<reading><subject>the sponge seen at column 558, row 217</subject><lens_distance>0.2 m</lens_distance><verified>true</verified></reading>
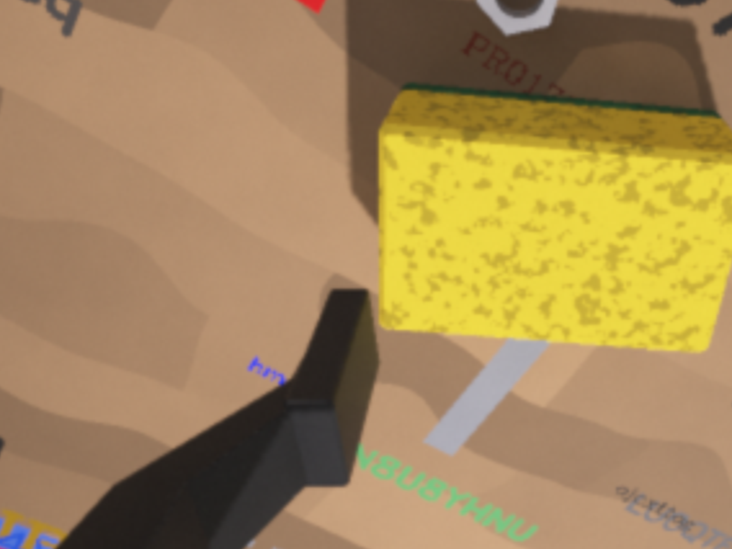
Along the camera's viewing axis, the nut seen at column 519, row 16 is 0.204 m out.
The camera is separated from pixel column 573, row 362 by 0.286 m.
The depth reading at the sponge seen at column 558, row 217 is 0.2 m.
